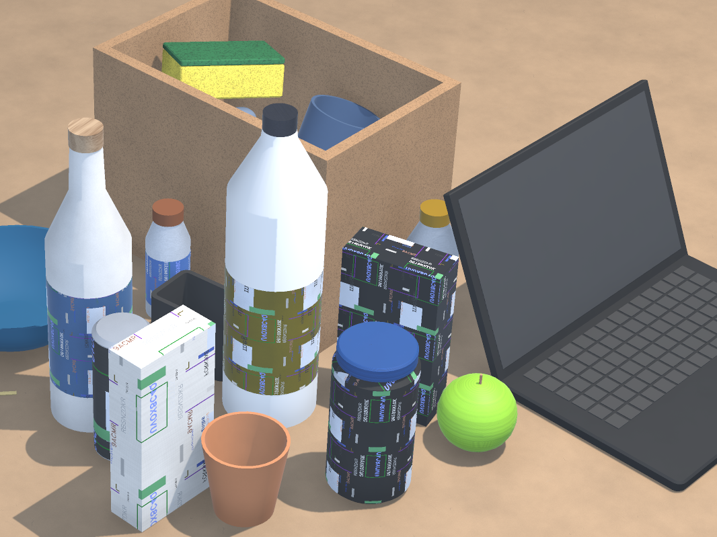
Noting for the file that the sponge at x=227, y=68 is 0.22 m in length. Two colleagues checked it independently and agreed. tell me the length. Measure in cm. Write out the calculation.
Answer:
True size ~ 22.0 cm (from the question)
No estimate is needed, so the answer is 22.0 cm.
